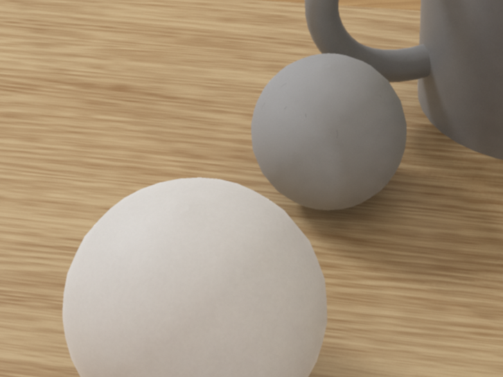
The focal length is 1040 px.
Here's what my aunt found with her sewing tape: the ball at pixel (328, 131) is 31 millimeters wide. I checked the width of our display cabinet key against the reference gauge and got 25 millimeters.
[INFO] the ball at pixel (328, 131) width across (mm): 31
